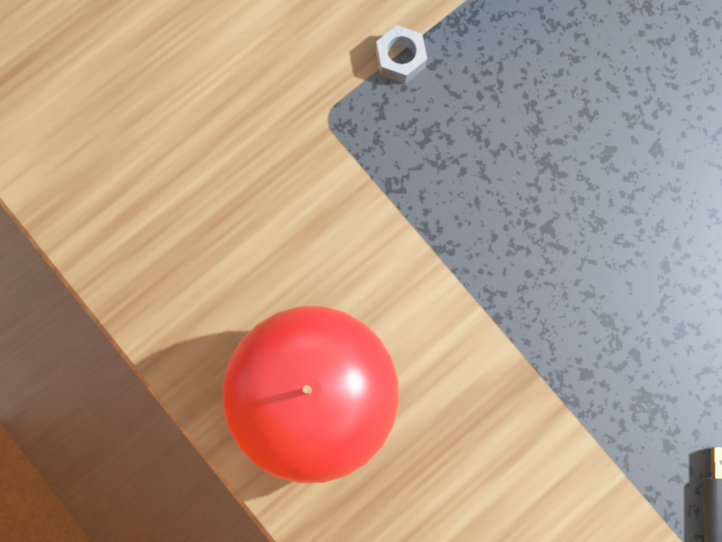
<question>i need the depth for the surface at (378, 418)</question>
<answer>32.8 centimetres.</answer>
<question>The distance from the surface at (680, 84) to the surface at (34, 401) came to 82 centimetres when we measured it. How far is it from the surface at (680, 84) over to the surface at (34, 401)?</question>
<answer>82 centimetres.</answer>
